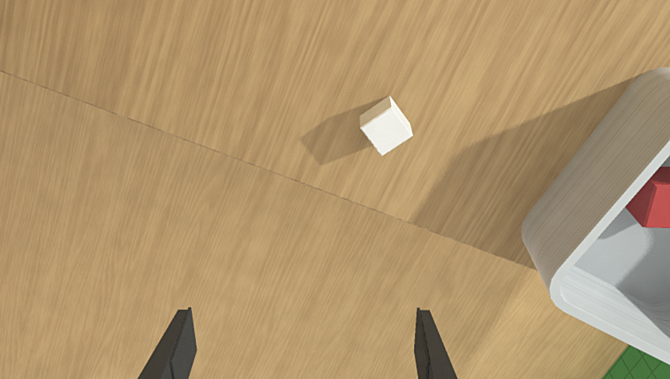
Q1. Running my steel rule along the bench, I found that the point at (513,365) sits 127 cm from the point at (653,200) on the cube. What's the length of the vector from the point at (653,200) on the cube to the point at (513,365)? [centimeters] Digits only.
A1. 127

